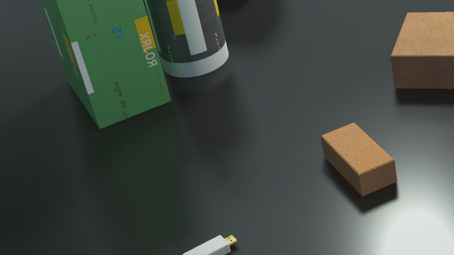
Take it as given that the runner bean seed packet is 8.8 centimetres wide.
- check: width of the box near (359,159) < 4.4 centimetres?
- yes
